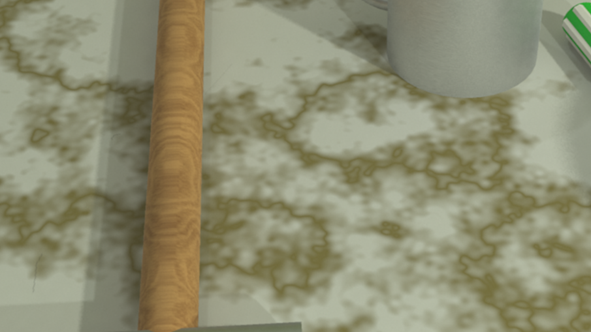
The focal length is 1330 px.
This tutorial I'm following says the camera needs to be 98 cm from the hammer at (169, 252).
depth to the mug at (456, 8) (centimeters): 64.6
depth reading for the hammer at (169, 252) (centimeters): 56.6
